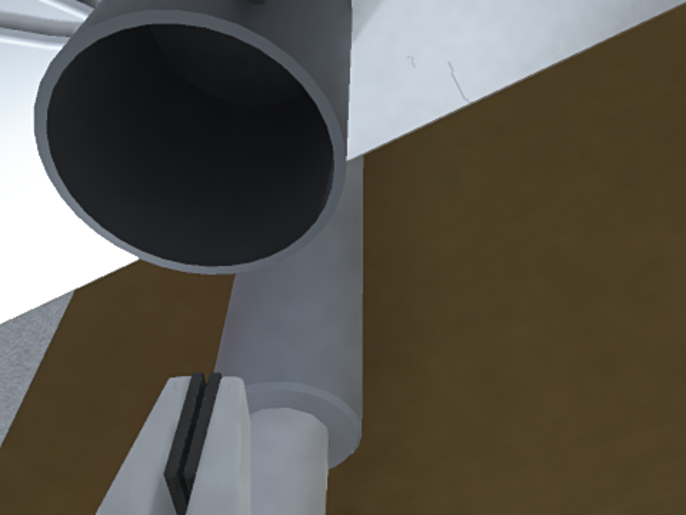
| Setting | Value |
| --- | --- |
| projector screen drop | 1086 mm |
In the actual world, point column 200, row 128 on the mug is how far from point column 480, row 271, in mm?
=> around 344 mm
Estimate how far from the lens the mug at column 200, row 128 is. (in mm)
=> around 249 mm
